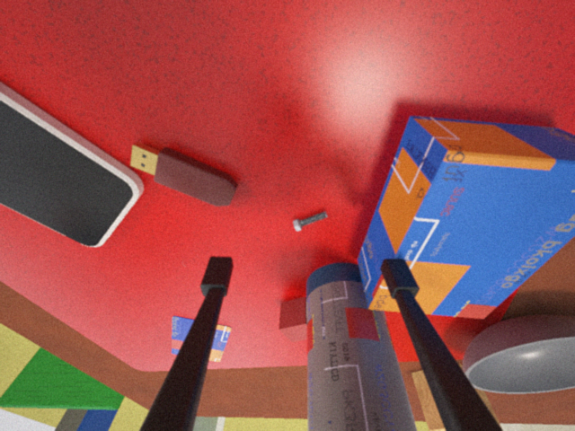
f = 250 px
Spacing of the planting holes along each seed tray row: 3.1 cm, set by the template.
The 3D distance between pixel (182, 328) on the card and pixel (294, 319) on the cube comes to 12 cm.
